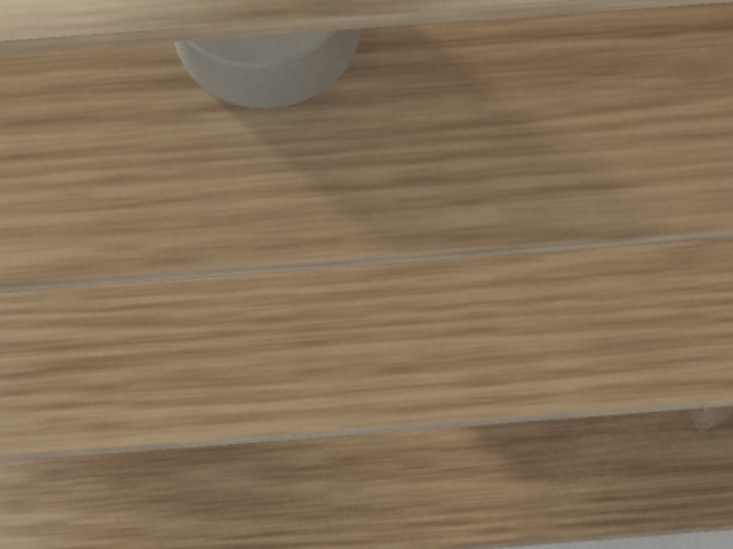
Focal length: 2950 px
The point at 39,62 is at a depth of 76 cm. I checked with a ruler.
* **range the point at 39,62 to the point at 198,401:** 15 cm
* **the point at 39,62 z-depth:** 76 cm
